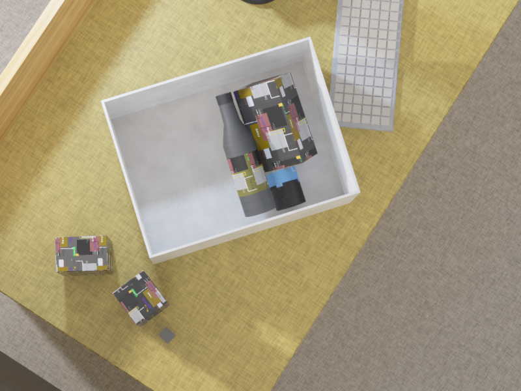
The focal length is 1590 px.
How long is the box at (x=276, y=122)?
17 cm

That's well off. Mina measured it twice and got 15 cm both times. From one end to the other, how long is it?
15 cm

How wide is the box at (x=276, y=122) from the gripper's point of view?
10 cm

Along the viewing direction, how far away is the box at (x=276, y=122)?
264 cm

